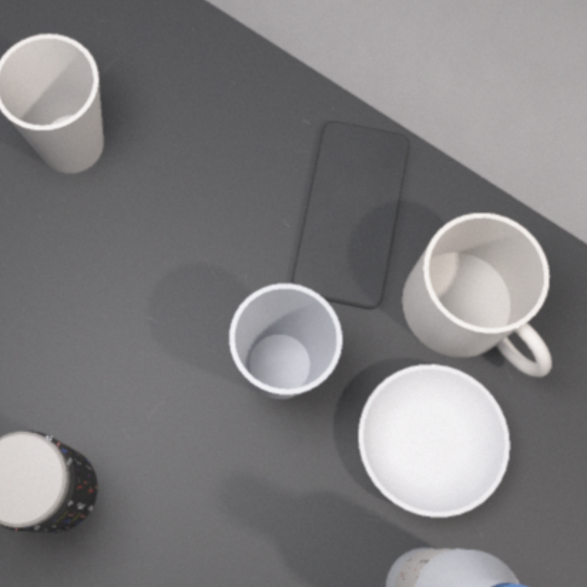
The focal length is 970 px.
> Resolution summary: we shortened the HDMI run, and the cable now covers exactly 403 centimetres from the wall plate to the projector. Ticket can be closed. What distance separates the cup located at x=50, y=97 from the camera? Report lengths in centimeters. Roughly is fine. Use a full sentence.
The camera sees the cup located at x=50, y=97 at a depth of 77 centimetres.
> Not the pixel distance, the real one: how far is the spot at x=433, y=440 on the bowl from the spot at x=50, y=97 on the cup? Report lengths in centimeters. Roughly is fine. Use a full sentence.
In the real scene, the spot at x=433, y=440 on the bowl and the spot at x=50, y=97 on the cup are separated by 40 centimetres, point to point.
